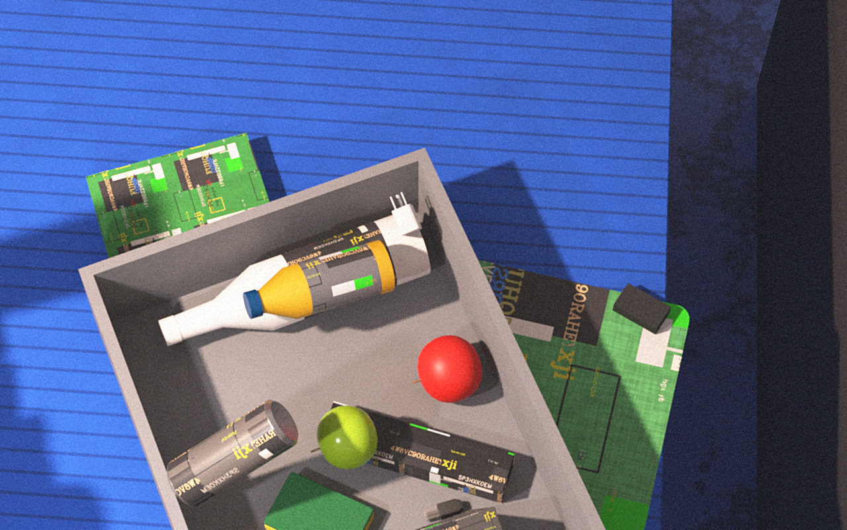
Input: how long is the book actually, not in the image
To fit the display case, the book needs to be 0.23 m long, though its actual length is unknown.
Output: Approximately 0.19 m.
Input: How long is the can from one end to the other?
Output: Approximately 0.14 m.
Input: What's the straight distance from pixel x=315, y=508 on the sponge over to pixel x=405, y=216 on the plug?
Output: Approximately 0.33 m.
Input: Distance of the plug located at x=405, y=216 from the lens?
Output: Approximately 2.18 m.
